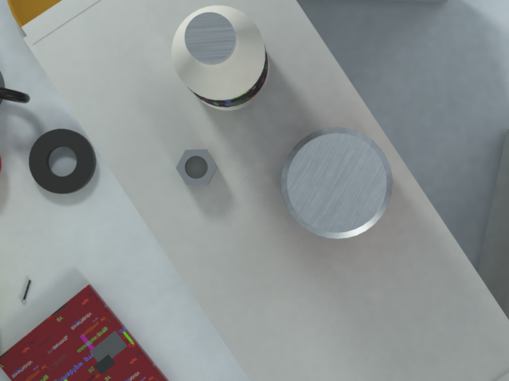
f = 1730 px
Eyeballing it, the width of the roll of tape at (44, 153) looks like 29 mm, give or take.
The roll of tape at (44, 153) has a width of 70 mm.
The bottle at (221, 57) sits 1026 mm from the camera.
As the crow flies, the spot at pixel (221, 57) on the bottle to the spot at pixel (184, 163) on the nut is 228 mm.
